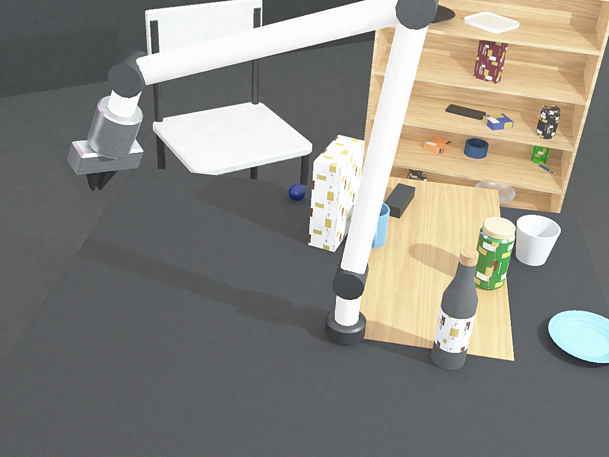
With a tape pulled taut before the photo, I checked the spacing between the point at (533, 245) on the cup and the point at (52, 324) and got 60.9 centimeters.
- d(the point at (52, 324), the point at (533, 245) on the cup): 60.9 centimeters
